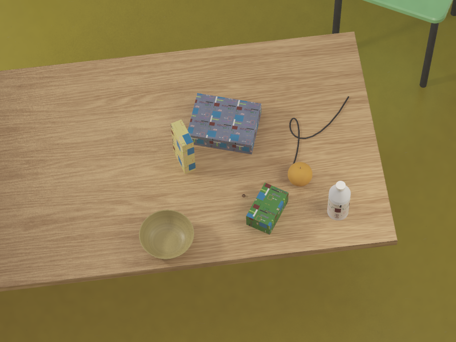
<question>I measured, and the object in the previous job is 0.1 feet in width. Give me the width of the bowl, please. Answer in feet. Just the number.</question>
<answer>0.6</answer>
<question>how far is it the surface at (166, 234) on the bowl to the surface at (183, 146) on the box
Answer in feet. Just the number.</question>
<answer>0.9</answer>
